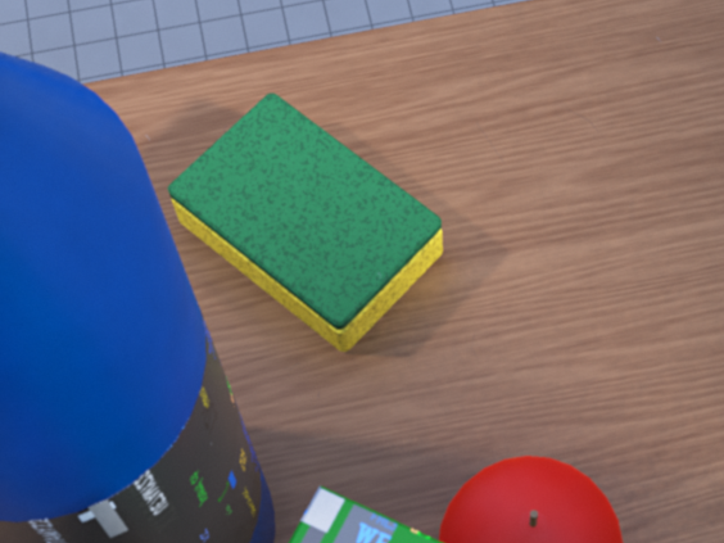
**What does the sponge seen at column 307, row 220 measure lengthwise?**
approximately 9.2 cm

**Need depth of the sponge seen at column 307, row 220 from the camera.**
approximately 56.8 cm

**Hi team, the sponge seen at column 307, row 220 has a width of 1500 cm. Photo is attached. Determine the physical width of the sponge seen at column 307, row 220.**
About 6.1 cm, going by the photo. Is 1500 cm a typo?

